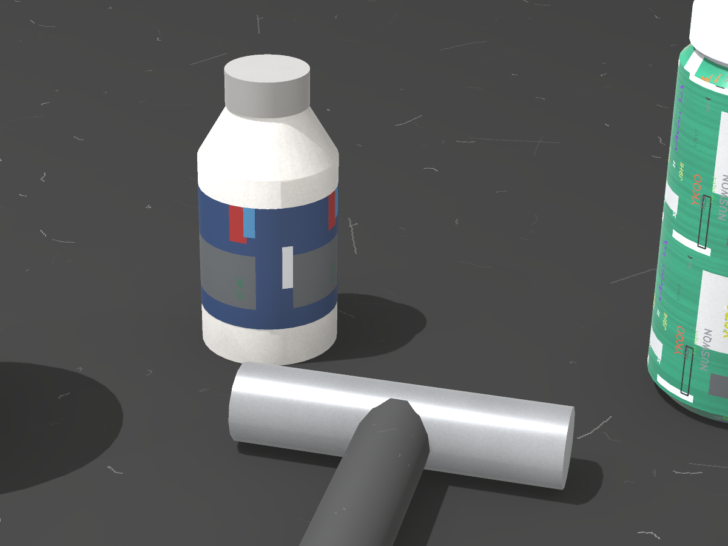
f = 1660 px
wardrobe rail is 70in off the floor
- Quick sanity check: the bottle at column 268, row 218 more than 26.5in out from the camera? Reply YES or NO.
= NO.
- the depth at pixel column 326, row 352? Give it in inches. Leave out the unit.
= 24.2
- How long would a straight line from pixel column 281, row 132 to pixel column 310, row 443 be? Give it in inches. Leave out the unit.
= 4.3
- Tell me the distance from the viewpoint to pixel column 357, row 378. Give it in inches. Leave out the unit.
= 21.4
